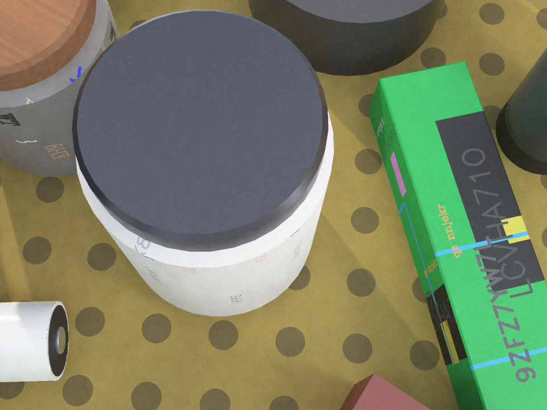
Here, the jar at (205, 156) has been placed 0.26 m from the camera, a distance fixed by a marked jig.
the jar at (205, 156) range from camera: 0.26 m.
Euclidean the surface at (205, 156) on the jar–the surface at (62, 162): 0.156 m.
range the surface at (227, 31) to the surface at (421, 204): 0.146 m.
